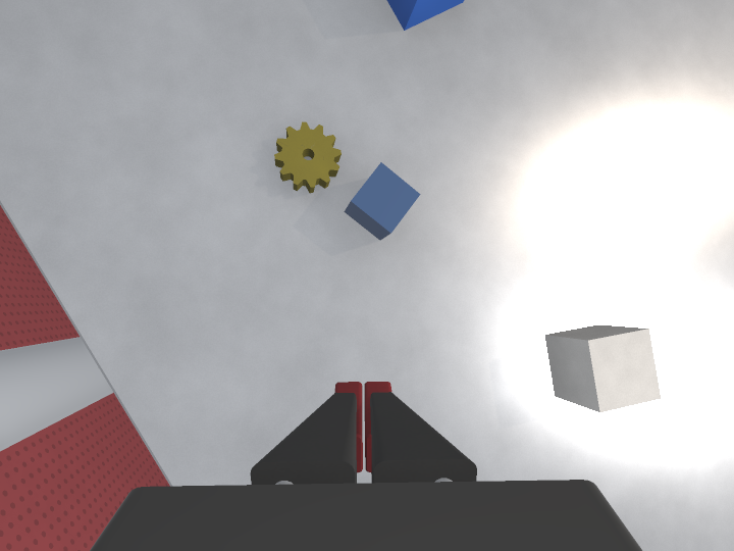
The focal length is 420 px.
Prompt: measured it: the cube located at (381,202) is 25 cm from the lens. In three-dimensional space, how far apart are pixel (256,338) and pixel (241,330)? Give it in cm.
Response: about 1.1 centimeters

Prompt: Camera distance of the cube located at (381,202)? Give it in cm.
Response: 25 centimeters

